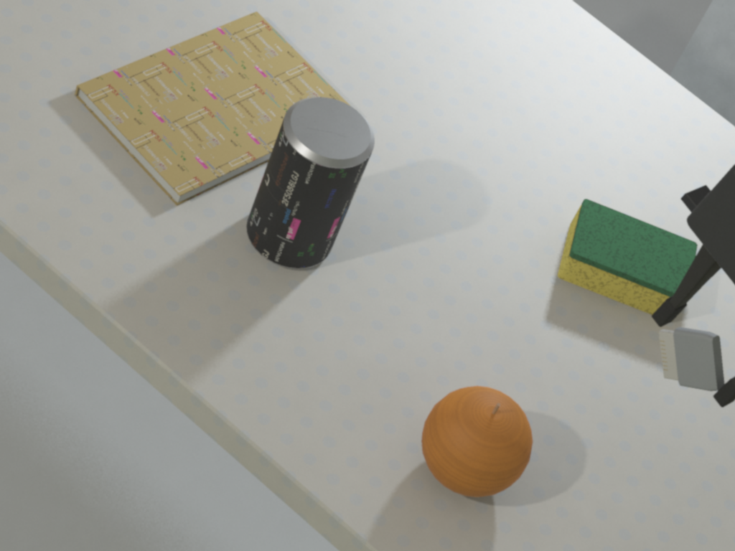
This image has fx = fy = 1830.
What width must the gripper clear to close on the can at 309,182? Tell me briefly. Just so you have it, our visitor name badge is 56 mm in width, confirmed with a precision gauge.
Width-wise, the can at 309,182 comes in at 64 mm.
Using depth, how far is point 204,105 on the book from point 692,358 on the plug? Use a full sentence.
Measured in 3D, the distance from point 204,105 on the book to point 692,358 on the plug is 520 mm.
